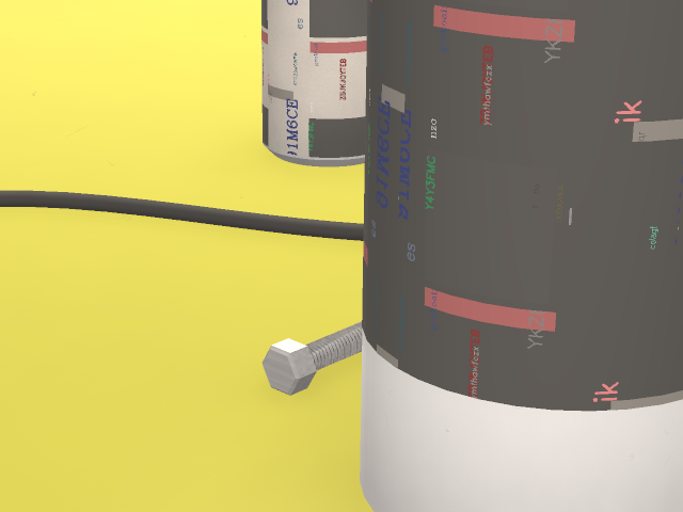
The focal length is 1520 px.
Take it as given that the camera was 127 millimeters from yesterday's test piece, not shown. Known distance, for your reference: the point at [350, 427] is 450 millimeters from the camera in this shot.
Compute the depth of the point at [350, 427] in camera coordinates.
450 millimeters

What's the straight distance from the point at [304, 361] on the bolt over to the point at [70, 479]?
85 millimeters

